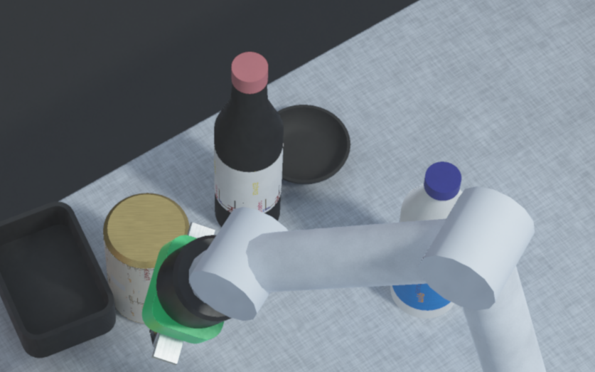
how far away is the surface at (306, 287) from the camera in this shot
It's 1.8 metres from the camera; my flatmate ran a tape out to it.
The depth is 1.8 metres.
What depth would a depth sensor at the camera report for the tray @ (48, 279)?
That's 2.34 metres.
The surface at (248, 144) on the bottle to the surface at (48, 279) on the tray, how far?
0.3 metres
